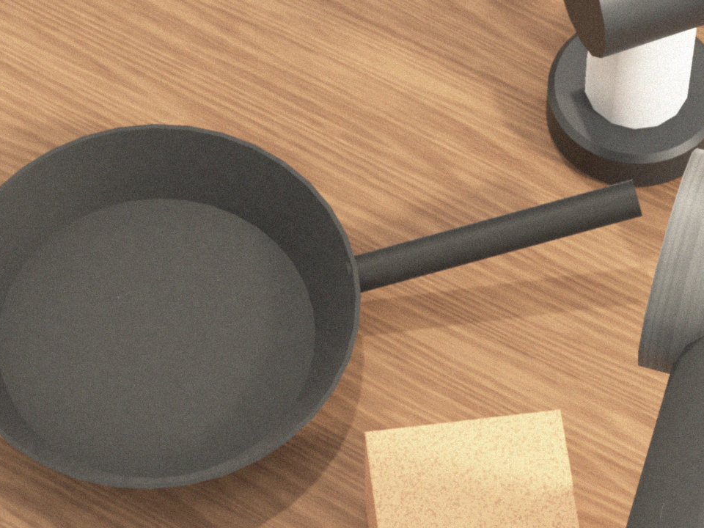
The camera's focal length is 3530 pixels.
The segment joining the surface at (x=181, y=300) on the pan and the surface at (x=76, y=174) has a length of 0.1 meters.
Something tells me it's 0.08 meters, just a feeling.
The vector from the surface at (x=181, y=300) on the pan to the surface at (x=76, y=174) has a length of 0.1 meters.
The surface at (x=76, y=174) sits 2.09 meters from the camera.
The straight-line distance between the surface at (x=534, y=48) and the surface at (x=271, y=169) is 0.2 meters.
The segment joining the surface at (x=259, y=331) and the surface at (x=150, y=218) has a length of 0.1 meters.
